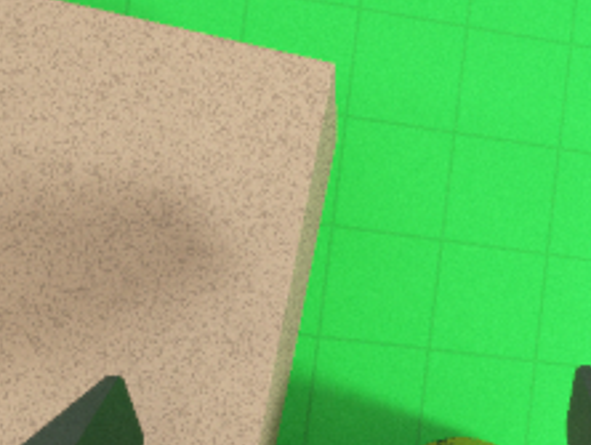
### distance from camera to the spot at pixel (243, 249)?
Roughly 193 mm.

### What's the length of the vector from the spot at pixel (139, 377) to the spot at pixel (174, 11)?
Roughly 164 mm.

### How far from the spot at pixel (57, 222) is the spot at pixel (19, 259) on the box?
Roughly 14 mm.

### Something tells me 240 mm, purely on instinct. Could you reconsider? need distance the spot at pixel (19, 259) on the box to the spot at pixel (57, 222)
Roughly 14 mm.

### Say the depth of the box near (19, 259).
Roughly 197 mm.

